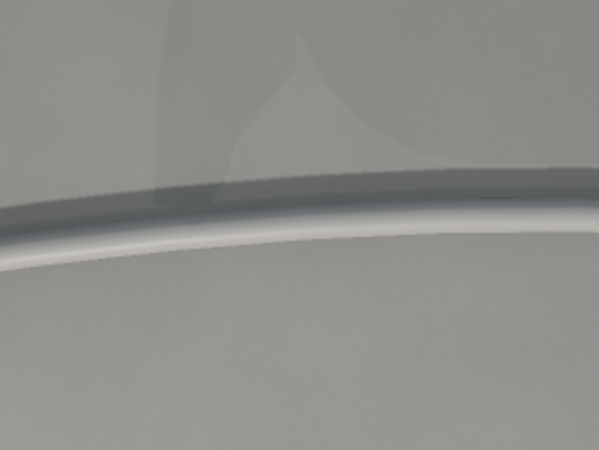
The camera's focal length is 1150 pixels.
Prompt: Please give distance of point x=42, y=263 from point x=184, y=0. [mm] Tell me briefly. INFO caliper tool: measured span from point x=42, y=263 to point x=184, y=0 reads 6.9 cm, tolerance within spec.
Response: A straight line from point x=42, y=263 to point x=184, y=0 would be 69 millimetres long.

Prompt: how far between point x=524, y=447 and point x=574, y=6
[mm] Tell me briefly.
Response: The segment joining point x=524, y=447 and point x=574, y=6 has a length of 105 millimetres.

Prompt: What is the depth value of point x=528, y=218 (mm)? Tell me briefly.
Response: Seen from the camera, point x=528, y=218 lies at a depth of 265 millimetres.

